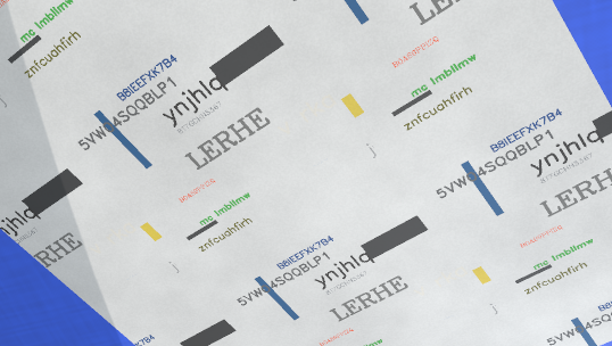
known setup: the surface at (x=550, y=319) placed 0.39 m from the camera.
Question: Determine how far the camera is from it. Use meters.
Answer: 0.39 m

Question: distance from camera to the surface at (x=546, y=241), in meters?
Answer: about 0.361 m

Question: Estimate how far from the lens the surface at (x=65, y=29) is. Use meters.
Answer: about 0.294 m

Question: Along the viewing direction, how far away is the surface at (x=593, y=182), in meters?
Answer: about 0.343 m

